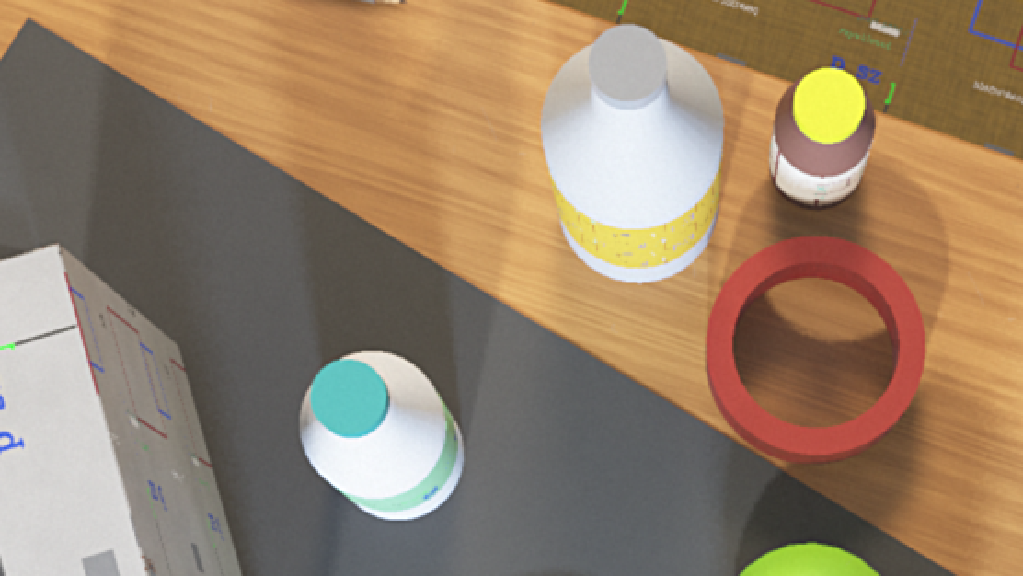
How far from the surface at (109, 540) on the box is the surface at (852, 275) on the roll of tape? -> approx. 41.3 centimetres
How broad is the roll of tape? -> approx. 9.9 centimetres
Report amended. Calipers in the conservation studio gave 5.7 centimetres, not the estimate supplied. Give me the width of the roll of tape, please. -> 5.7 centimetres
